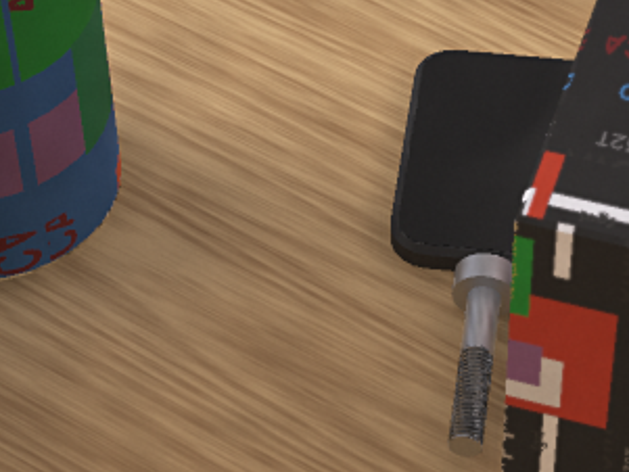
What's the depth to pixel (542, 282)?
Pixel (542, 282) sits about 35.3 cm away.

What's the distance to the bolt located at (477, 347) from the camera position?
It's roughly 56.2 cm from the lens.

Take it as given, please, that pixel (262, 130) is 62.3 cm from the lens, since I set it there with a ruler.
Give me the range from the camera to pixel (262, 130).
The camera is 62.3 cm from pixel (262, 130).

